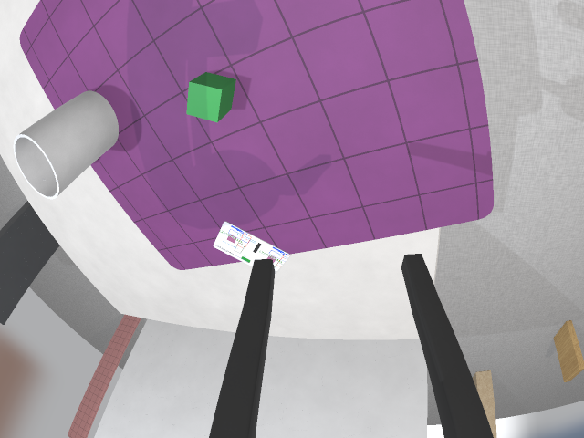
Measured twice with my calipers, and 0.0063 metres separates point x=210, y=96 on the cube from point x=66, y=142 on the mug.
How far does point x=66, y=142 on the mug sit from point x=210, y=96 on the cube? It looks closer to 0.145 metres, so I'd double-check that 0.0063 metres.
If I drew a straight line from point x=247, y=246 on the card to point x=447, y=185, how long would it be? 0.232 metres
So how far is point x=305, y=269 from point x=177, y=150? 0.203 metres
